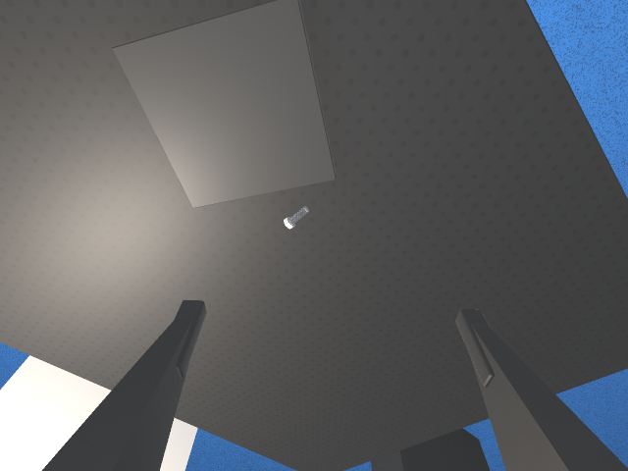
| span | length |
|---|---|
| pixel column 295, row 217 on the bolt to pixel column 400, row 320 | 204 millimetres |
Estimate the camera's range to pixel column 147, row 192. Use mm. approx. 321 mm
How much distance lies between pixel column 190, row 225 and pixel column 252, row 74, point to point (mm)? approx. 171 mm
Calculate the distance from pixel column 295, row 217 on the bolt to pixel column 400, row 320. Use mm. 204 mm
